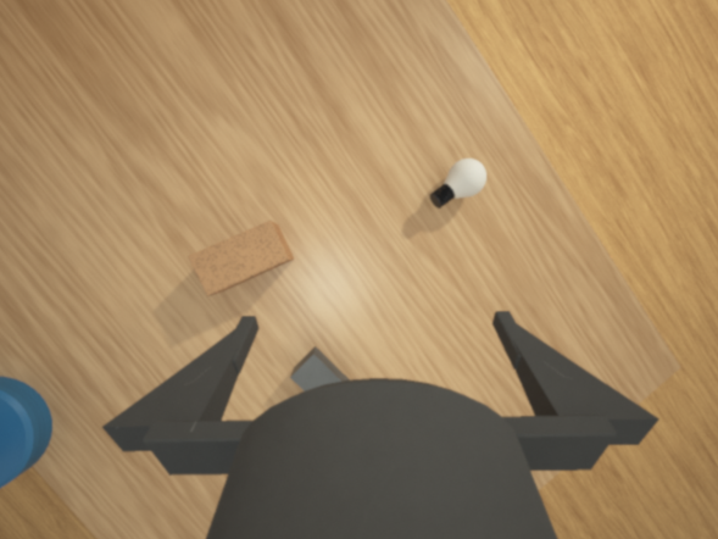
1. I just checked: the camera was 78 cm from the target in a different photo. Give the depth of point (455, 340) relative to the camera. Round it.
~31 cm
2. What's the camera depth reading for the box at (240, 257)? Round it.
~25 cm
